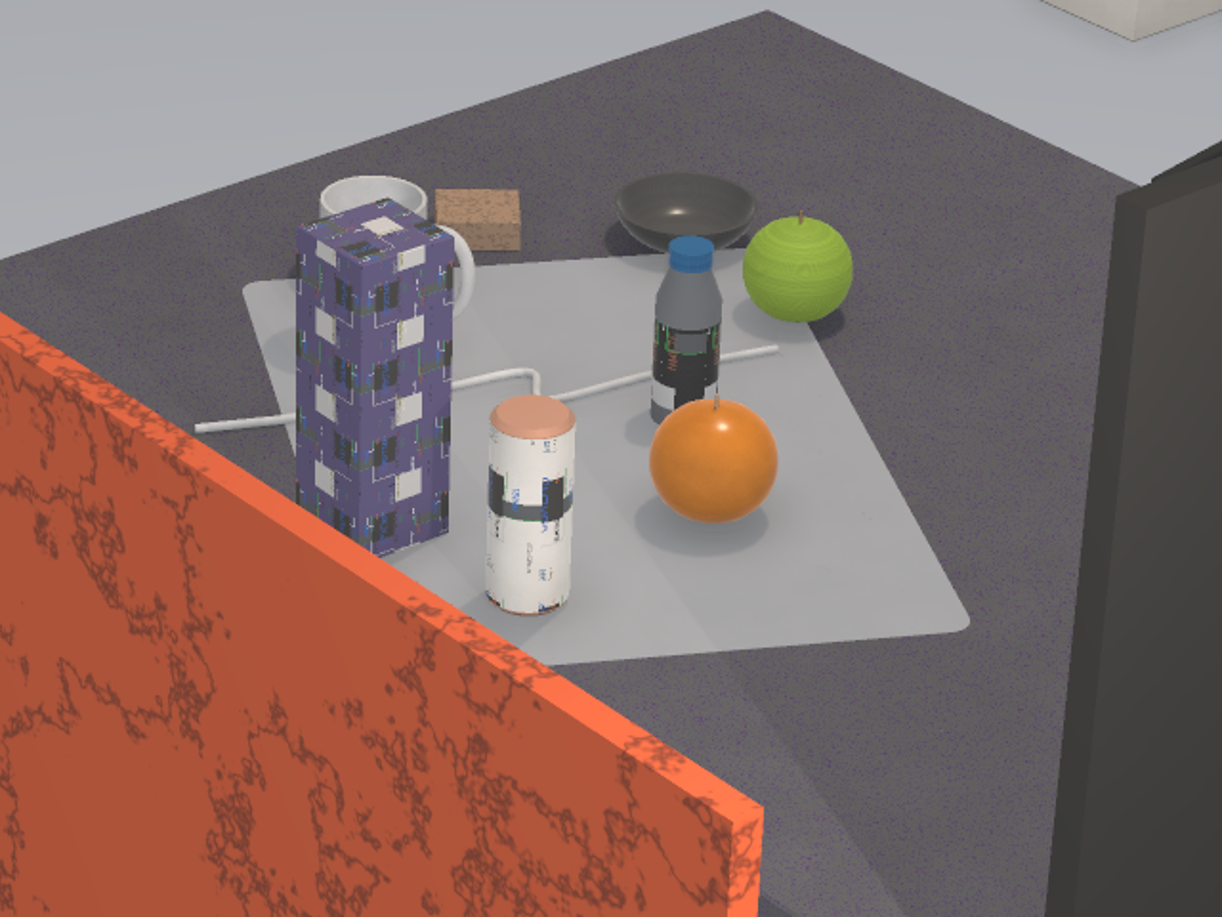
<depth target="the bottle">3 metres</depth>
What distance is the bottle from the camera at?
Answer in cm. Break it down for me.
Distance from the camera: about 300.0 cm (your figure)
Answer: 300.0 cm
